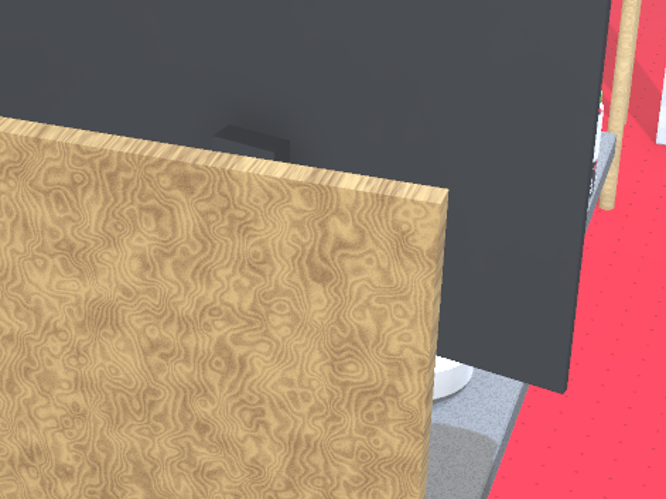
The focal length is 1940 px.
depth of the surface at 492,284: 147 cm
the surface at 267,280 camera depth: 117 cm
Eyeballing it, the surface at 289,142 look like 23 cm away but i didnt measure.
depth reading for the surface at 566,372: 147 cm
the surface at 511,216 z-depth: 143 cm
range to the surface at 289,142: 150 cm
